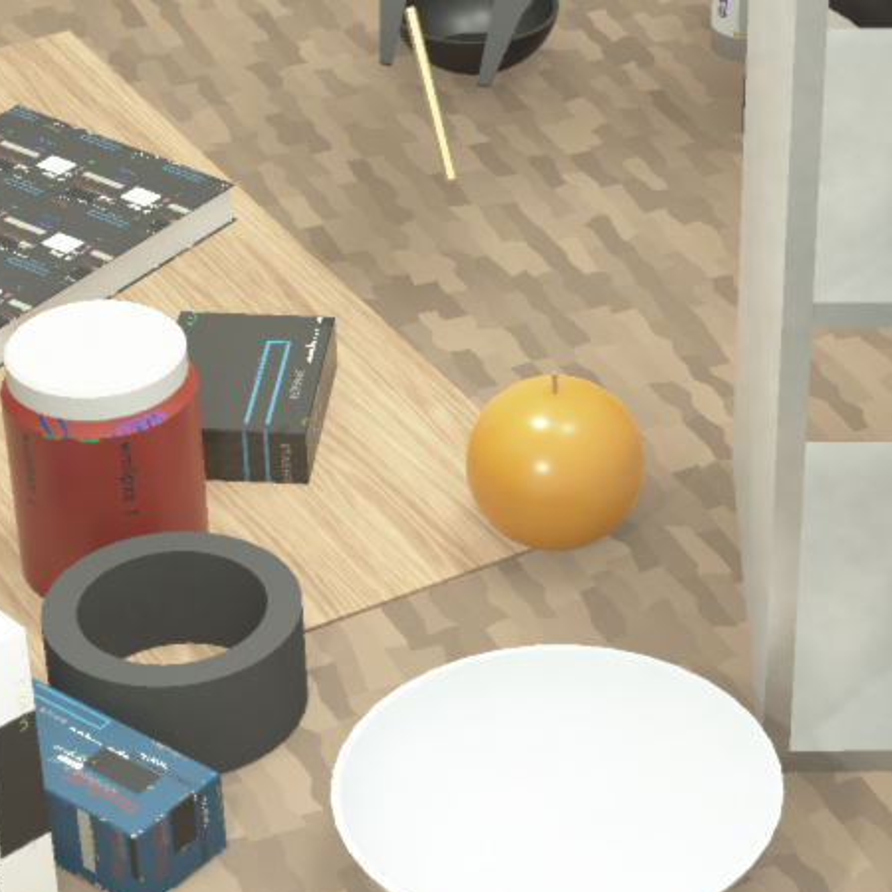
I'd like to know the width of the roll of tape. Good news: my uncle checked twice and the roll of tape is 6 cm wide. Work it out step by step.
Actual size = 6.0 cm (as stated)
No estimate is needed, so the answer is 6.0 cm.
